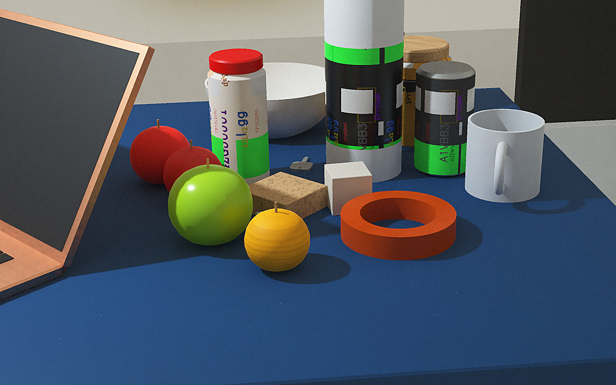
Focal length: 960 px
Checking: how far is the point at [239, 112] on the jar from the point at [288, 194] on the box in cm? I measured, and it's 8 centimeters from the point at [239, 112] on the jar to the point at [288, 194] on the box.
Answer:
8
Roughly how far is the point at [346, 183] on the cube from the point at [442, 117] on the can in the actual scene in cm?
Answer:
11.1
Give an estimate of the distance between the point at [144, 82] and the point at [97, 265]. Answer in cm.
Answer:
294.7
